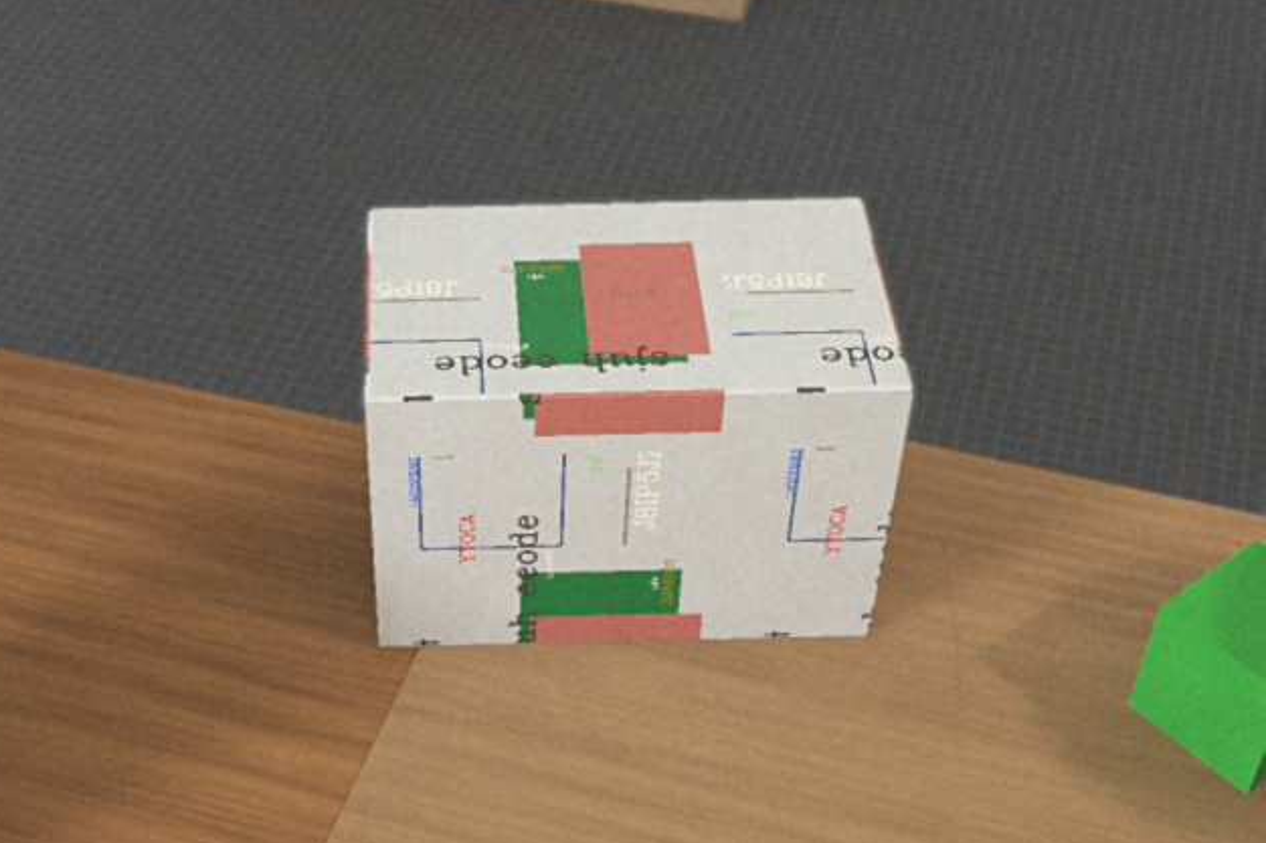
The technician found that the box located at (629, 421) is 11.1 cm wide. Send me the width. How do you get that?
True span = 11.1 cm, as given
So the width is 11.1 cm.
